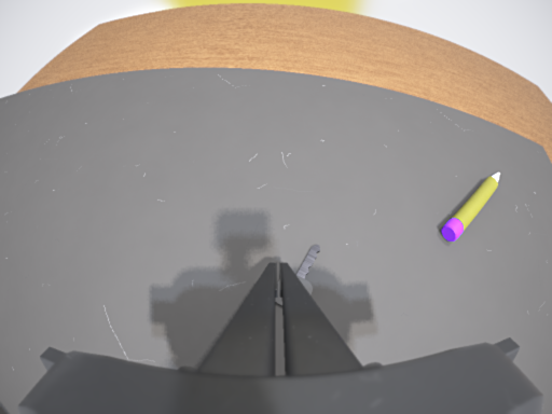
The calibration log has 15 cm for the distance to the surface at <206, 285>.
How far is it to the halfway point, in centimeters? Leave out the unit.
7.5
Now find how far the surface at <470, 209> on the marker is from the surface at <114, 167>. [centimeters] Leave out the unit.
30.1
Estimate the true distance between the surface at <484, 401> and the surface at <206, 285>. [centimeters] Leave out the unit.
14.9
